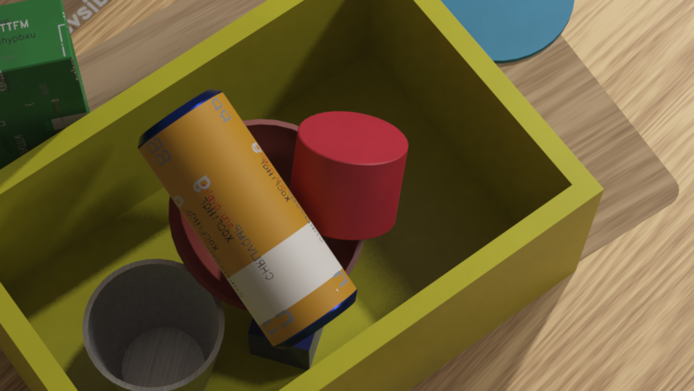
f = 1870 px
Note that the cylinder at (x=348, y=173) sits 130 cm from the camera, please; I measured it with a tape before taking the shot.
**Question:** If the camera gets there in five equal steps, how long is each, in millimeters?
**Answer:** 260 millimetres.

